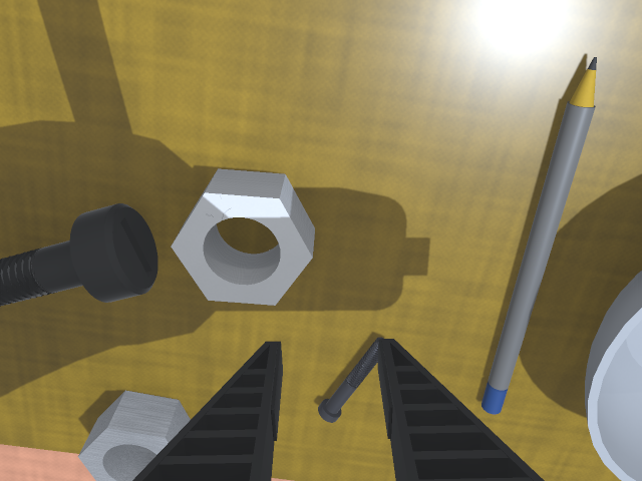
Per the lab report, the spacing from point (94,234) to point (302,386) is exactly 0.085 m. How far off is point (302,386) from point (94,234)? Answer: 0.085 m.
